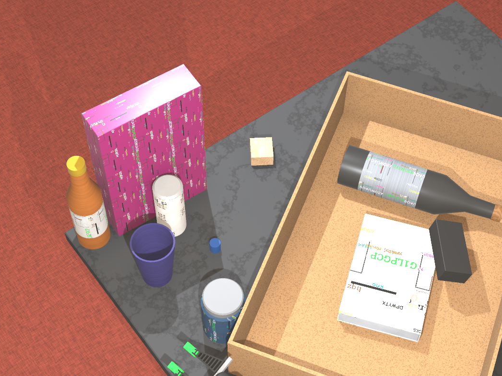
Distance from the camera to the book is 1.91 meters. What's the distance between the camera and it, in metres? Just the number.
1.91

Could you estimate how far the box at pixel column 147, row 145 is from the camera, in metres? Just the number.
1.82

